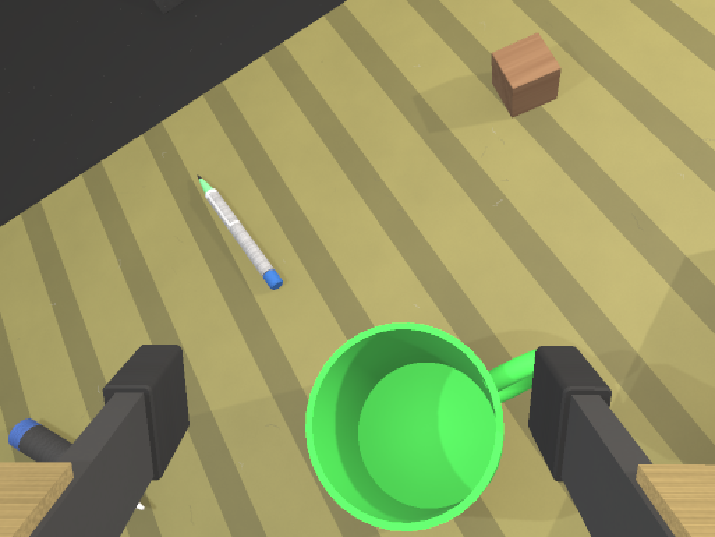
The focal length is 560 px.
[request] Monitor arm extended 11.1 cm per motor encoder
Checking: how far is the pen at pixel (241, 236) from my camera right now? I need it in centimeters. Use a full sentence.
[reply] The pen at pixel (241, 236) is at a depth of 37.4 cm.
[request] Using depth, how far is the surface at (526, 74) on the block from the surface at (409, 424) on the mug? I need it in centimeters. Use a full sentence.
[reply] The Euclidean distance from the surface at (526, 74) on the block to the surface at (409, 424) on the mug measures 22.1 cm.
